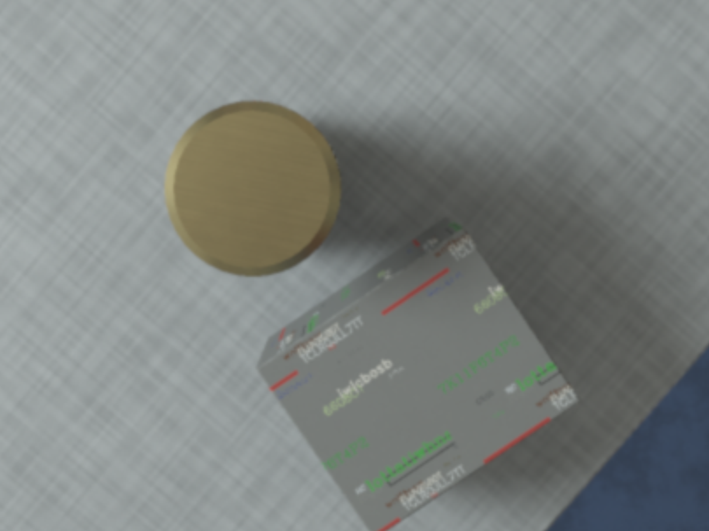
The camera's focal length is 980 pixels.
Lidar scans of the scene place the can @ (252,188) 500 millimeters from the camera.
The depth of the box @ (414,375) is 579 millimeters.
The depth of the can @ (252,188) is 500 millimeters.
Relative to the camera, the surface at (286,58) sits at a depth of 660 millimeters.
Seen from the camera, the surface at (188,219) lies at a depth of 501 millimeters.
